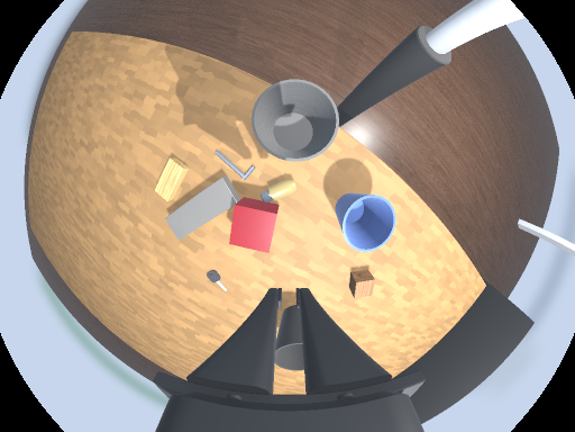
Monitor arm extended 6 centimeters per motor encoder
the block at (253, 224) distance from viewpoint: 23 centimeters
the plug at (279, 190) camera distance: 25 centimeters
